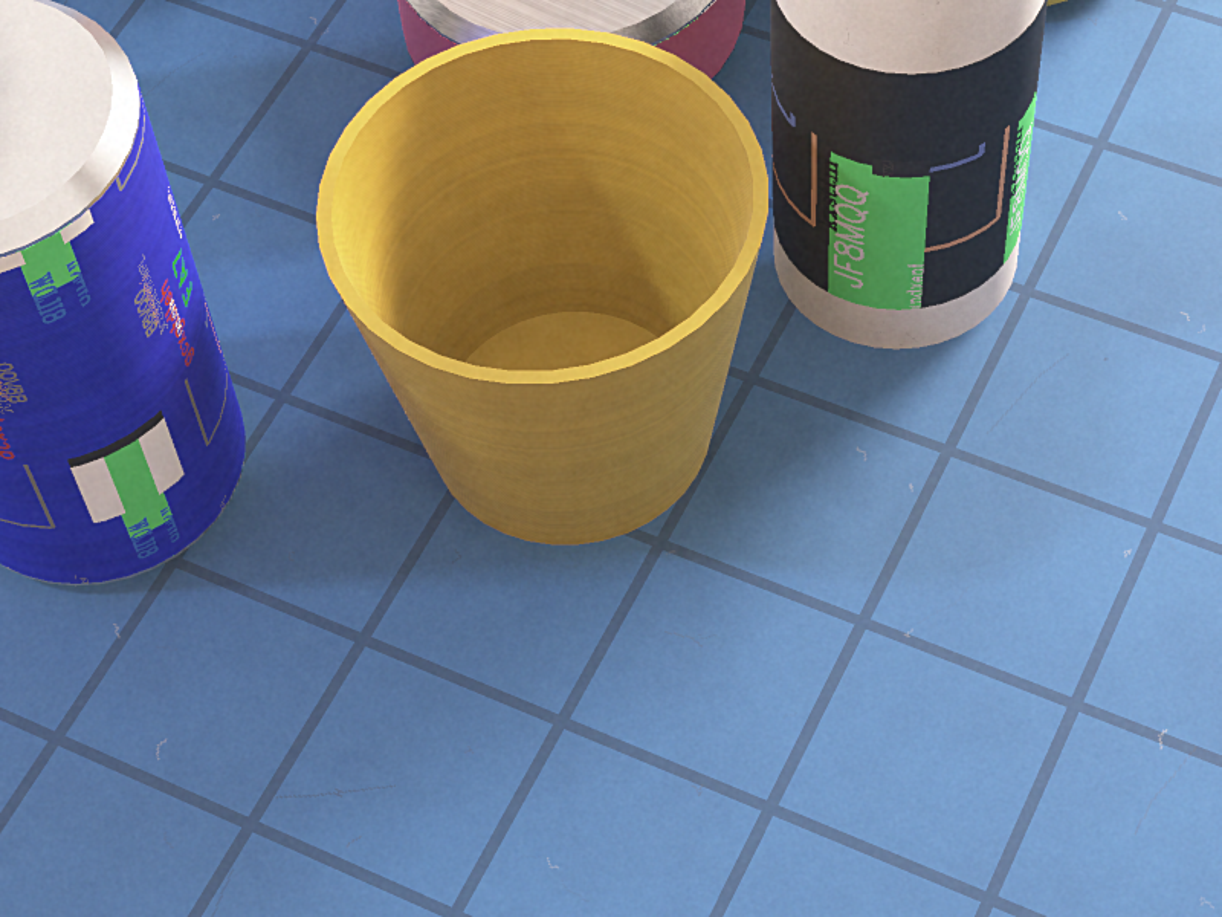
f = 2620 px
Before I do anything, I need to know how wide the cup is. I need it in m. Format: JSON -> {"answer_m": 0.086}
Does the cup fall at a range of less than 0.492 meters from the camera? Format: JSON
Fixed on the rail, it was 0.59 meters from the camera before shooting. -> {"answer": false}
